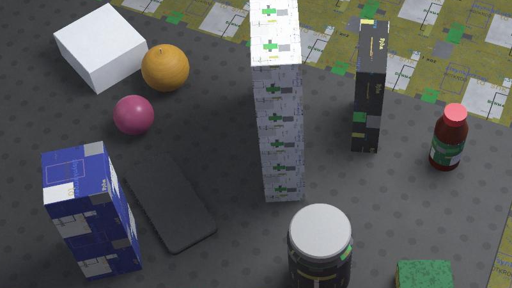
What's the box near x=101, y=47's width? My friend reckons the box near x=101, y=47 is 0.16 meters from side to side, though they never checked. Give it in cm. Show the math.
Depth ≈ 115.4 cm
Endpoints: (71, 66), (134, 28)
Span in pixels = √((134 − 71)² + (66 − 28)²) = 74 px
Focal length ≈ 750 px
Physical span = depth × span in pixels ÷ focal length = 115.4 × 74 ÷ 750 = 11.4 cm
